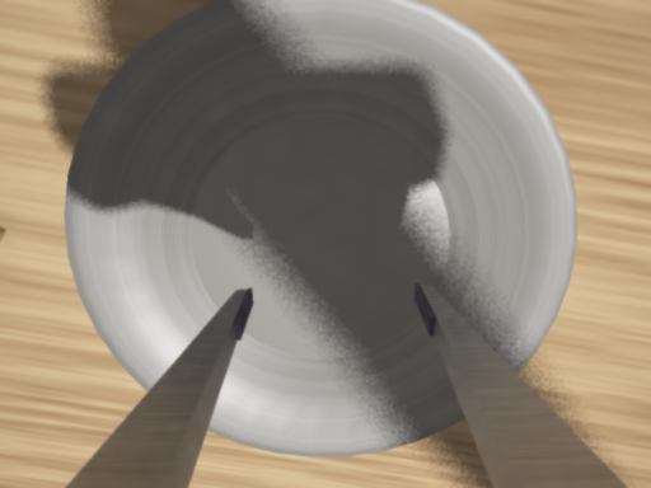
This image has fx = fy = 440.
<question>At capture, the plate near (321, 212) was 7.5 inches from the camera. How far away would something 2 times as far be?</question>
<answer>15 inches</answer>
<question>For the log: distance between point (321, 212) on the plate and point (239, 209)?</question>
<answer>1.4 inches</answer>
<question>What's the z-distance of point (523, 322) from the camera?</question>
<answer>7.4 inches</answer>
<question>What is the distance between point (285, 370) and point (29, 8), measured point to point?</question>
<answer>7.3 inches</answer>
